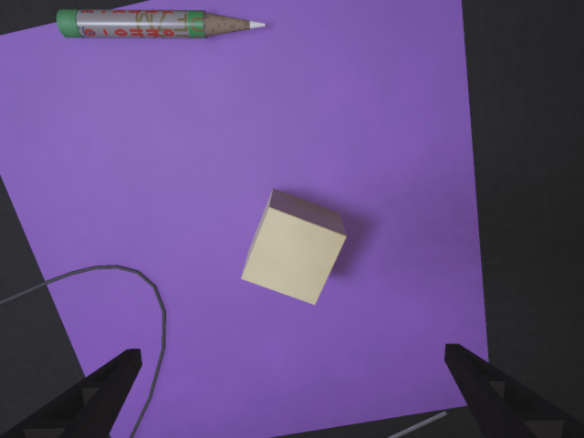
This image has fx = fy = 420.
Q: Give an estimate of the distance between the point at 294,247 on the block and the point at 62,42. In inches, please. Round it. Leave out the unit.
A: 9
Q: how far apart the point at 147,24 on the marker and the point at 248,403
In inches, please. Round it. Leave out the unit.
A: 13
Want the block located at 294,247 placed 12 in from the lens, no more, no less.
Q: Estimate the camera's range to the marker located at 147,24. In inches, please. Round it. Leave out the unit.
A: 11
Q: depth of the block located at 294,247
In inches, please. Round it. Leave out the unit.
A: 11
